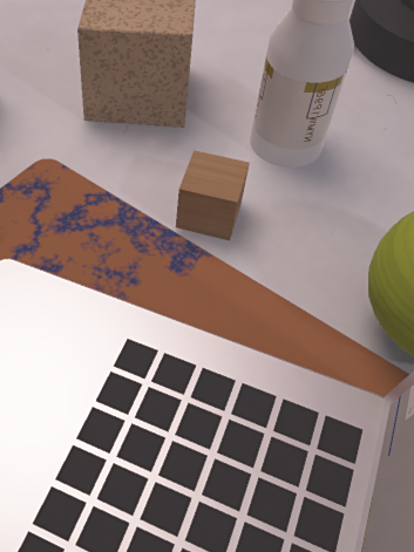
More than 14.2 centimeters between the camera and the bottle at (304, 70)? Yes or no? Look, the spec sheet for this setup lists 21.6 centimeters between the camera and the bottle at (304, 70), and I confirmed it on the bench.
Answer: yes
